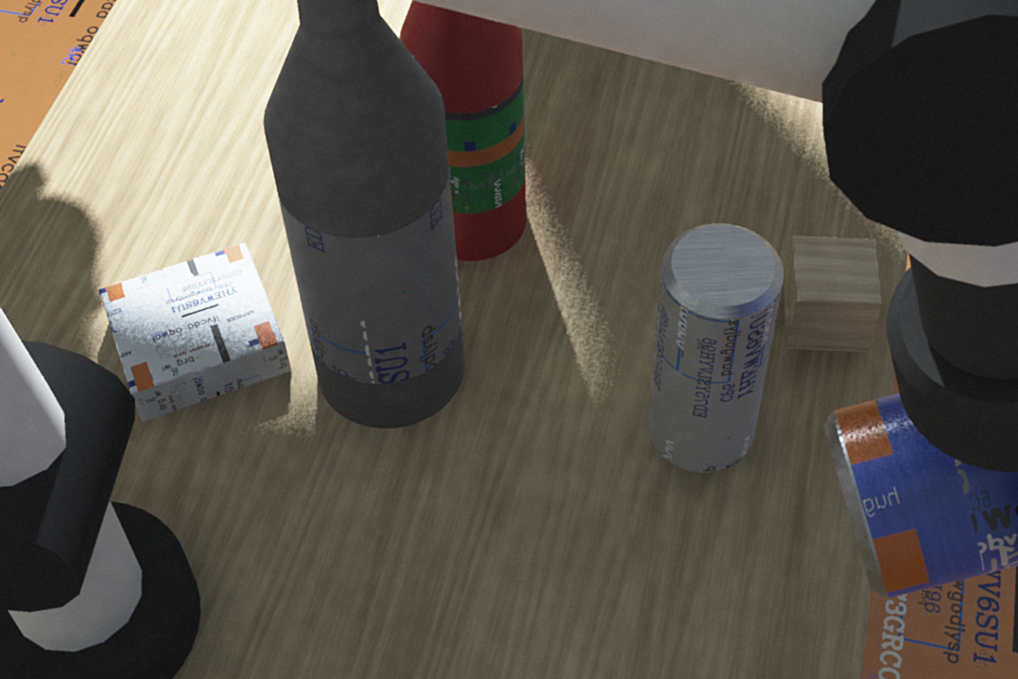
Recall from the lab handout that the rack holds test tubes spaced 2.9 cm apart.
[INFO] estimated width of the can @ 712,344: 5.1 cm.
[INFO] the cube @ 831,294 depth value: 76.4 cm.
